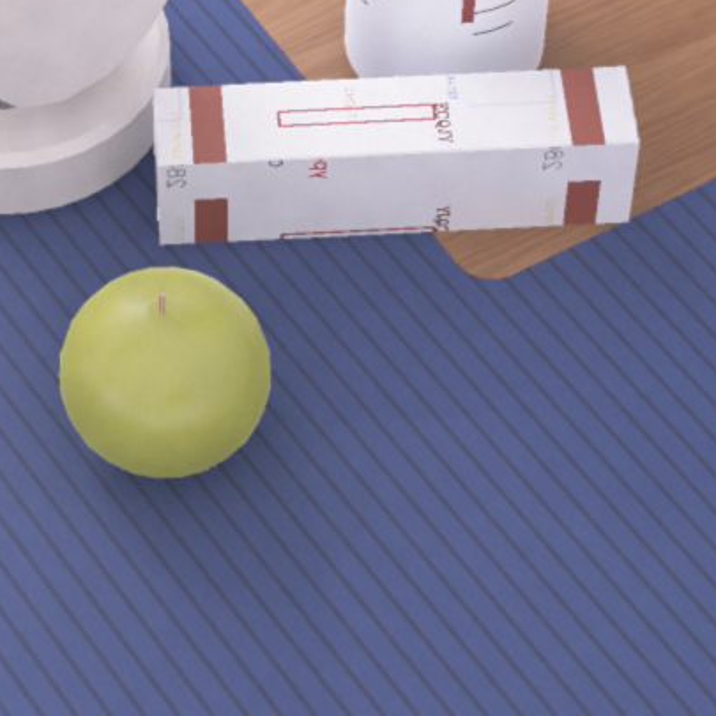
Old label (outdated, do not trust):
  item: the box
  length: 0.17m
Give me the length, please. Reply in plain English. 0.18m, roughly.
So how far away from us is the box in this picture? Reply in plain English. Depth: 1.22m.
